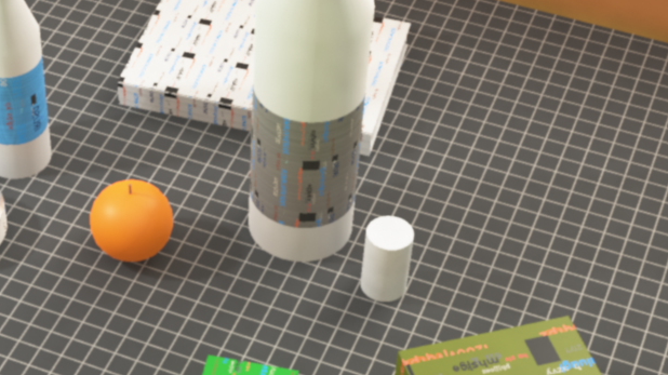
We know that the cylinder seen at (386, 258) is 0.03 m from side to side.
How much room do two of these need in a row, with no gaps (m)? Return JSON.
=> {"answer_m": 0.06}
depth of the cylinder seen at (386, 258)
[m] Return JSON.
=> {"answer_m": 1.01}
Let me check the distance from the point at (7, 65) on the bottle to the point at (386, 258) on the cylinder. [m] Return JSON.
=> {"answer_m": 0.28}
